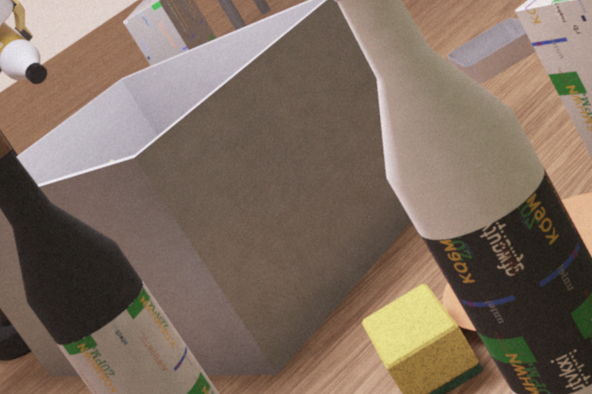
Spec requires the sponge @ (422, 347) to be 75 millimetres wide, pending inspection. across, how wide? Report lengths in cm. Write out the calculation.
Depth ≈ 70.4 cm
Edge pixels: (386, 367), (457, 324)
Span in pixels = √((457 - 386)² + (367 - 324)²) = 83 px
Focal length ≈ 1050 px
Physical span = depth · span in pixels / focal length = 70.4 · 83 / 1050 = 5.6 cm
